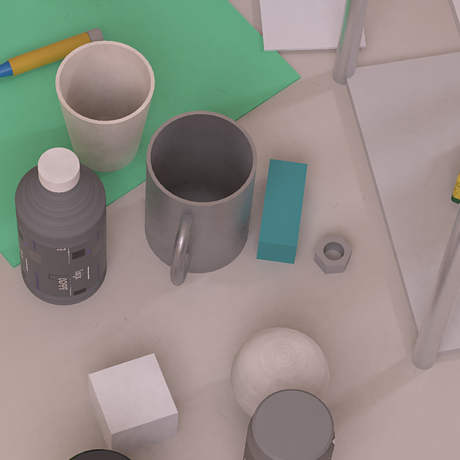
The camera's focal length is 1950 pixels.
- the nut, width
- 0.03 m.
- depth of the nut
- 1.54 m.
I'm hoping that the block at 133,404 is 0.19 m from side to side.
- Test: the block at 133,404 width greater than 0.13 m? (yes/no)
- No.
